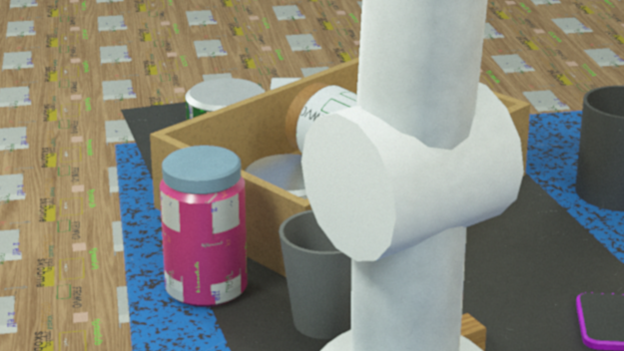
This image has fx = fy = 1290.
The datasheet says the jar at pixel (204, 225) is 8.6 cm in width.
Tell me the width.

8.6 cm wide.

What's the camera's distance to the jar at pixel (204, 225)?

Depth: 132 cm.

